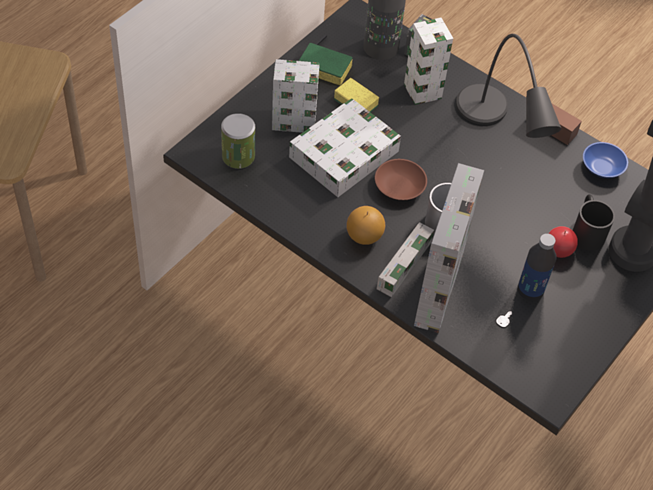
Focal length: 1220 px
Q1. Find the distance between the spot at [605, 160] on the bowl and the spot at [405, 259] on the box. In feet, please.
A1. about 1.9 ft

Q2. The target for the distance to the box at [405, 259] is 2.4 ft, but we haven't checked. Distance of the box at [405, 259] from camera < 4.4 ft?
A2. nope

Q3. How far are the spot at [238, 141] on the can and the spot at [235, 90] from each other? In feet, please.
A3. about 1.5 ft

